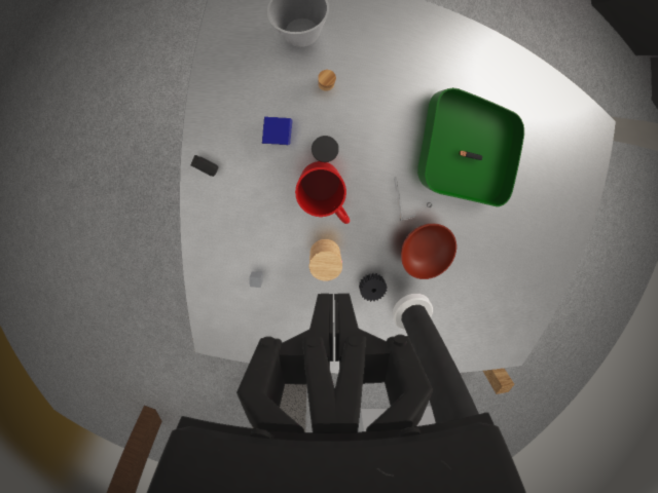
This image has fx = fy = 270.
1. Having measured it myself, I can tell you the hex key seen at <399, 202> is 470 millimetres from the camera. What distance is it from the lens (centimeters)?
47 cm.
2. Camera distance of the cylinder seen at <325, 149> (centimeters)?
Roughly 37.8 cm.
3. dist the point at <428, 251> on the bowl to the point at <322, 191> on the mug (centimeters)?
Roughly 24.1 cm.
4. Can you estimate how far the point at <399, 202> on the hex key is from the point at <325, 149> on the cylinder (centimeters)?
Roughly 17.4 cm.
